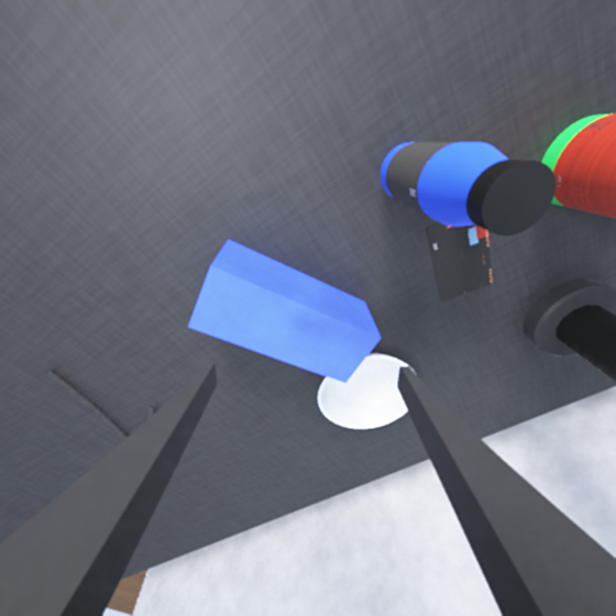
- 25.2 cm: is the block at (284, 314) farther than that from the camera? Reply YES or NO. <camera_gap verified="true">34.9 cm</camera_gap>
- YES.
